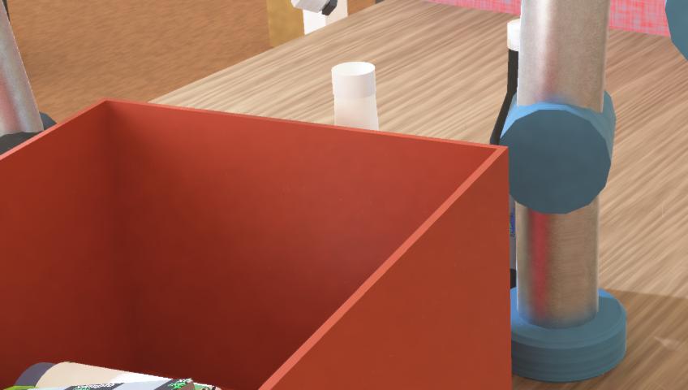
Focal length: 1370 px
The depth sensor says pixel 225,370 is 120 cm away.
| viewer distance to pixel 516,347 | 118.7 cm |
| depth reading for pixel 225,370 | 120 cm |
